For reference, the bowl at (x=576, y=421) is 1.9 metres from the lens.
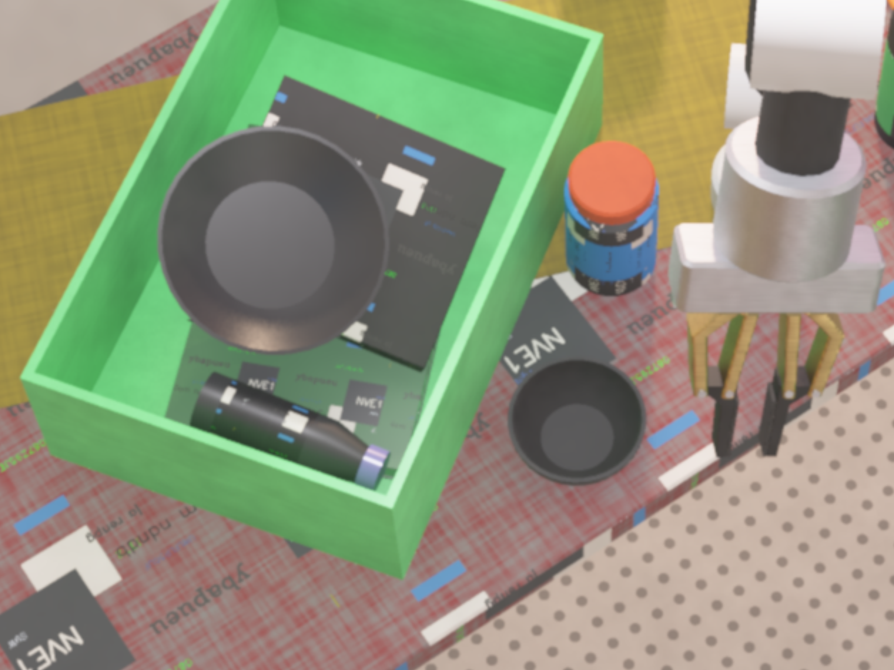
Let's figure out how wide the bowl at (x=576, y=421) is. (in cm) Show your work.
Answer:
Distance: about 190.0 cm (given)
Edge pixels: (508, 421), (646, 421)
Size in pixels = 646 - 508 = 138 px
Focal length: about 2870 px
Physical size = distance * size in pixels / focal length = 190.0 * 138 / 2870 = 9.1 cm
